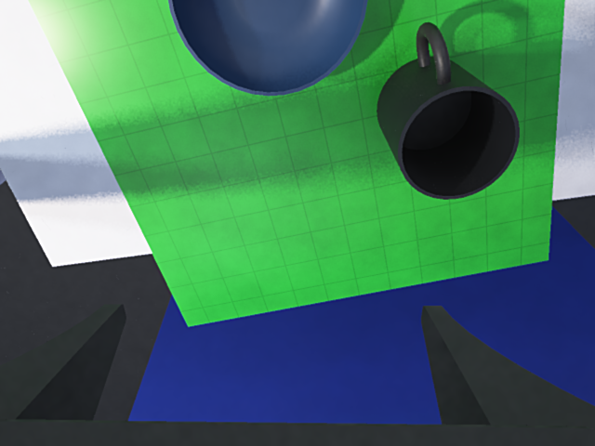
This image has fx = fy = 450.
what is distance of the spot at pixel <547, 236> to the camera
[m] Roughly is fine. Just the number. 0.49
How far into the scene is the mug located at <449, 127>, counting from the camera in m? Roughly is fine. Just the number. 0.42
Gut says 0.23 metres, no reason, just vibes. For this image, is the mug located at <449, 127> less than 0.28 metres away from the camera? no
